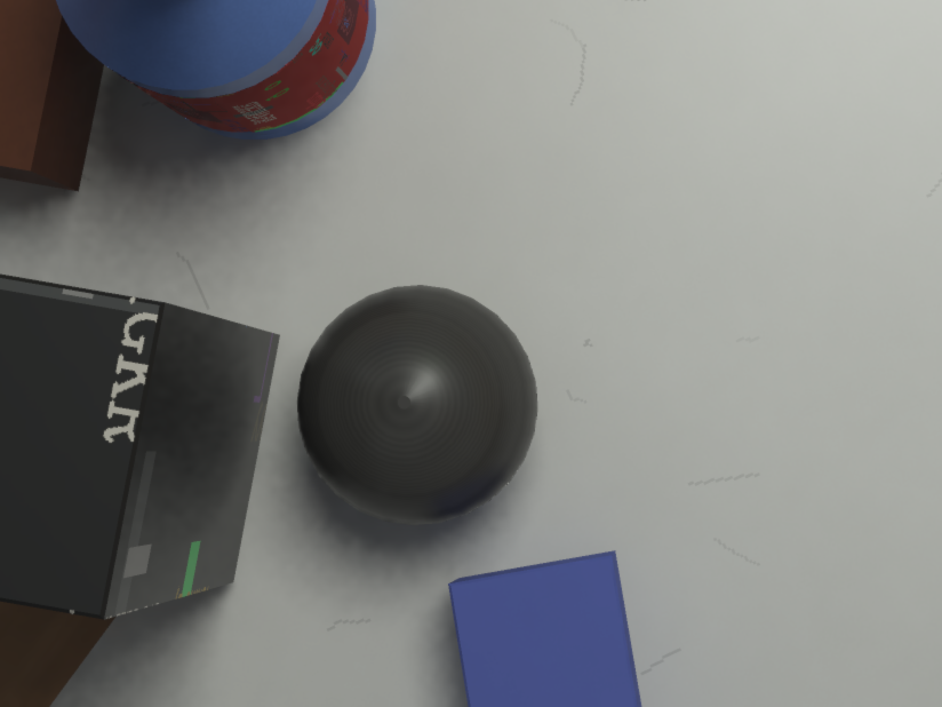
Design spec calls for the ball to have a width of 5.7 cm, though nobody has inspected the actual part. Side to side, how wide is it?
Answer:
Around 5.5 cm.
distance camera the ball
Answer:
Around 55 cm.
